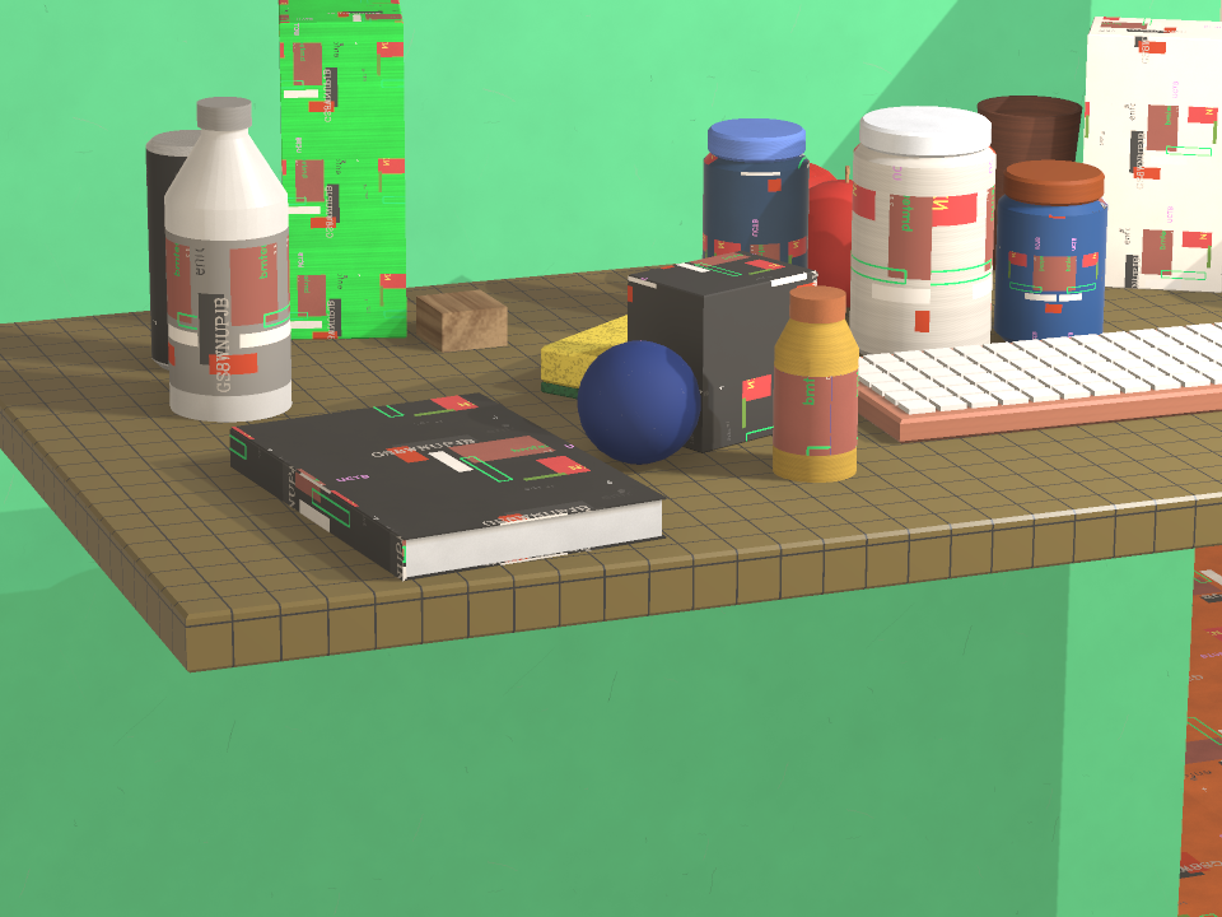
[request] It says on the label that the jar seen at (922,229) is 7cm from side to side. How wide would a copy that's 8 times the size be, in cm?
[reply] 56cm
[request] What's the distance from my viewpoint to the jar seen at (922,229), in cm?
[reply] 205cm
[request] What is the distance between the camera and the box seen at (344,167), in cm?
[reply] 208cm
